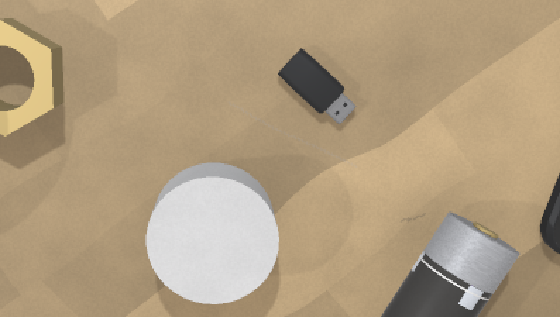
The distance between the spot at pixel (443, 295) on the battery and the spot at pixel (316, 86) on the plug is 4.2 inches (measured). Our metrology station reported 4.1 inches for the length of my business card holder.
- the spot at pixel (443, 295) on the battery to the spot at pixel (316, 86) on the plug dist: 4.2 inches
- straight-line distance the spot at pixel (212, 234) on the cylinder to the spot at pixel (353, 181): 2.9 inches
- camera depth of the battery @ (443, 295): 13.1 inches
